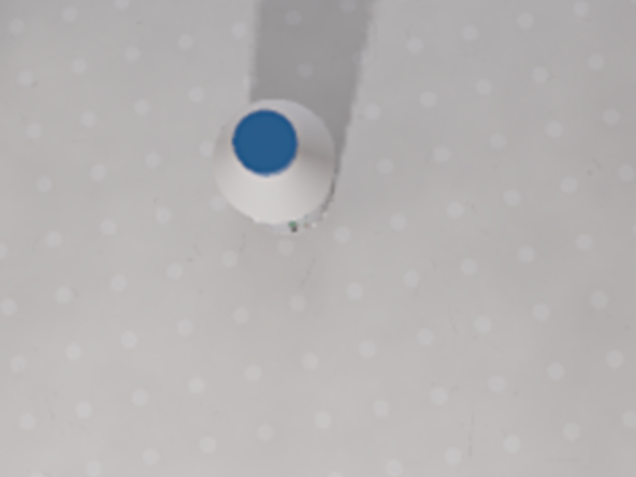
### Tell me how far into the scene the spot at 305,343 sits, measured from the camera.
The spot at 305,343 sits 21.5 inches from the camera.

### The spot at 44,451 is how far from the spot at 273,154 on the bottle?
Measured in 3D, the distance from the spot at 273,154 on the bottle to the spot at 44,451 is 12 inches.

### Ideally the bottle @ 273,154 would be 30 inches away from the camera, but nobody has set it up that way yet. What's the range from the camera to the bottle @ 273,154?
The bottle @ 273,154 sits 14.3 inches from the camera.

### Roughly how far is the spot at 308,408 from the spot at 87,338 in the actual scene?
The distance from the spot at 308,408 to the spot at 87,338 is 6.2 inches.

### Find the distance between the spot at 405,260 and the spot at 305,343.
Measured point to point, the spot at 405,260 and the spot at 305,343 are 3.5 inches apart.

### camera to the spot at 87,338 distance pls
Measured from the camera, the spot at 87,338 is 21.6 inches away.

